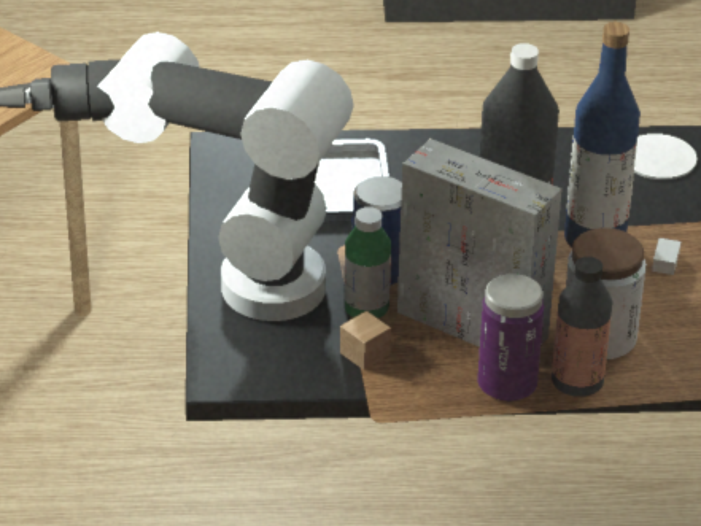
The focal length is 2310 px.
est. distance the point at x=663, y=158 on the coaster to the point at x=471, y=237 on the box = 0.48 m.
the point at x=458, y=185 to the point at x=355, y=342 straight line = 0.22 m.
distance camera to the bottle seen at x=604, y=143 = 2.7 m.
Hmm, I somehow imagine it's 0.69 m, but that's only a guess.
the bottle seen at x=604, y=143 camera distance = 2.7 m.
